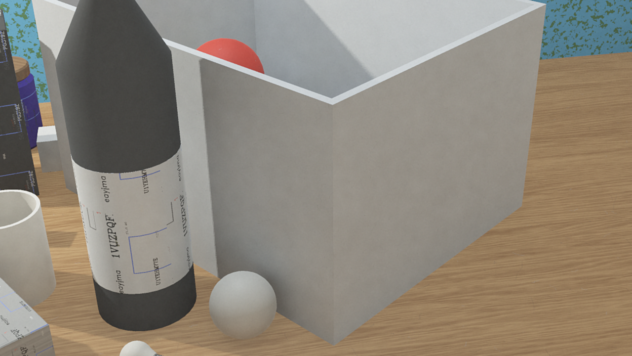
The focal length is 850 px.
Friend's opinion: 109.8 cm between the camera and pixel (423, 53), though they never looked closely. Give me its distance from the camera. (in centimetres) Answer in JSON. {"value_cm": 90.4}
